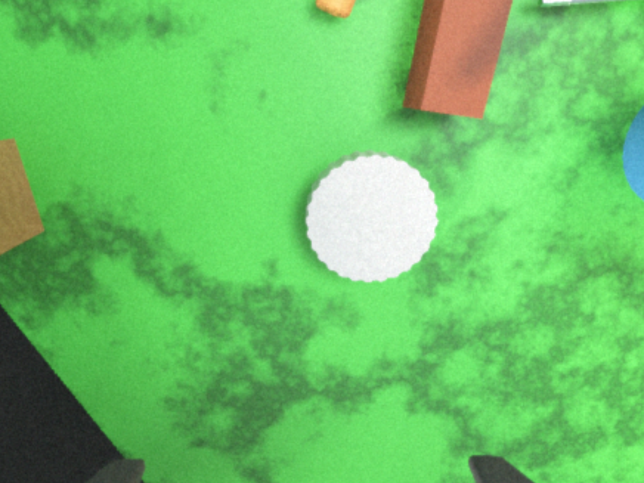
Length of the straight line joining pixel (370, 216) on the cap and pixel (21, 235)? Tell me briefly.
~14.2 cm
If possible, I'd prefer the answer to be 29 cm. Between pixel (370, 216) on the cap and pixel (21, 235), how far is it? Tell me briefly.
About 14.2 cm apart.
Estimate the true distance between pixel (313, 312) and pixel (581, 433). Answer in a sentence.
It comes to 15.3 cm.
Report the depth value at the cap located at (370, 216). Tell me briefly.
19.1 cm or so.
